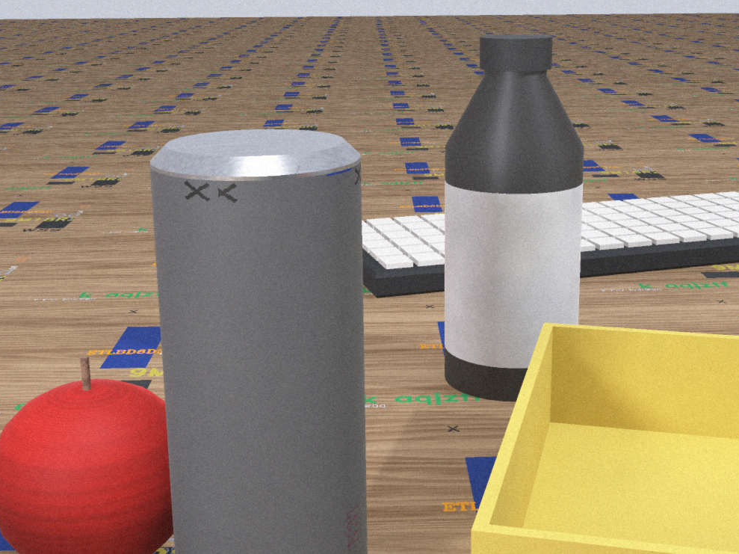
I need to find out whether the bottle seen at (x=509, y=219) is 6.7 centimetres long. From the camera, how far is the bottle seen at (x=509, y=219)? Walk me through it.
Real span ≈ 15.1 cm
Edges: (509, 401), (517, 35)
Span in the image = √((517 - 509)² + (401 - 35)²) = 366 px
Focal length ≈ 1060 px
Depth = focal length · real span / span in the image = 1060 · 15.1 / 366 = 43.7 cm
